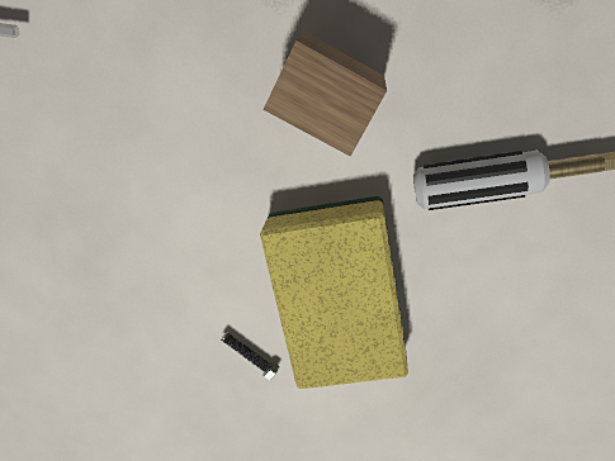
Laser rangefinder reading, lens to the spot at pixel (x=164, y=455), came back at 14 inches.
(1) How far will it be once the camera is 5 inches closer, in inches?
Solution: 9 inches
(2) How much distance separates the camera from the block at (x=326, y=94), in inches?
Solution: 9.1 inches
